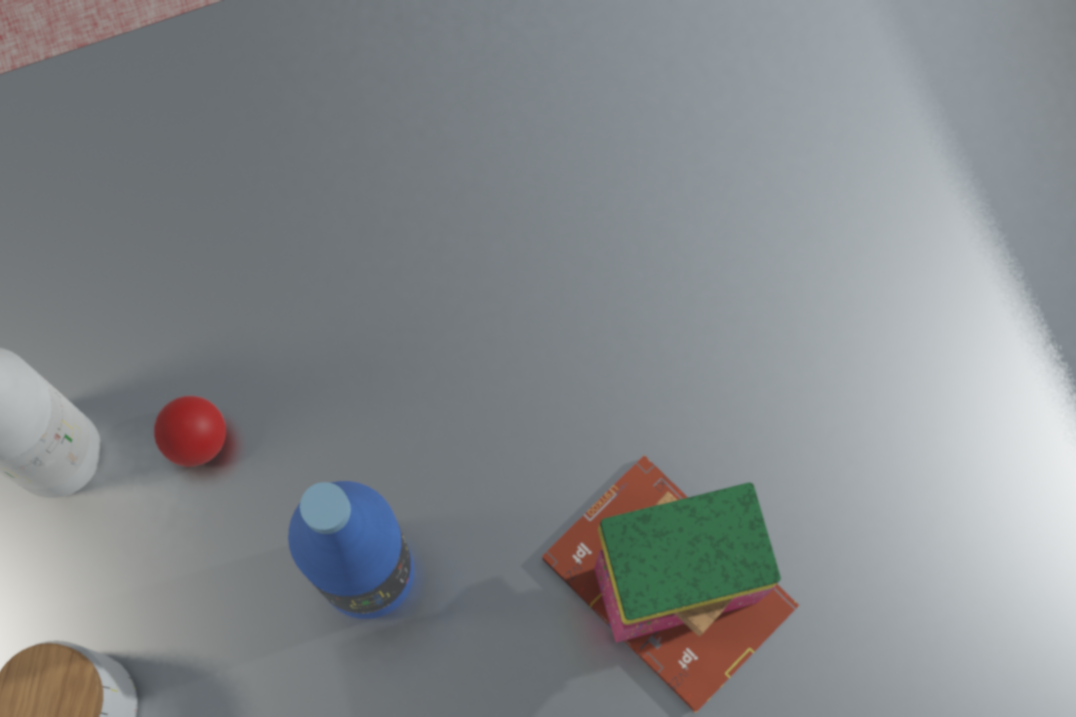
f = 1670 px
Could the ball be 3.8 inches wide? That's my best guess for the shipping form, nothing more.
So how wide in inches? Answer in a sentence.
The ball measures 2.2 inches across.

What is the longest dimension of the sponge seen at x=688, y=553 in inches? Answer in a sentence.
Along its longest axis, the sponge seen at x=688, y=553 measures 4.5 inches.

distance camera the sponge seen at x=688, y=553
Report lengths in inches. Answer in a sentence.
Measured from the camera, the sponge seen at x=688, y=553 is 45.9 inches away.

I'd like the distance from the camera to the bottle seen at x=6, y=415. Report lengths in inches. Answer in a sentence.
Seen from the camera, the bottle seen at x=6, y=415 lies at a depth of 45.5 inches.

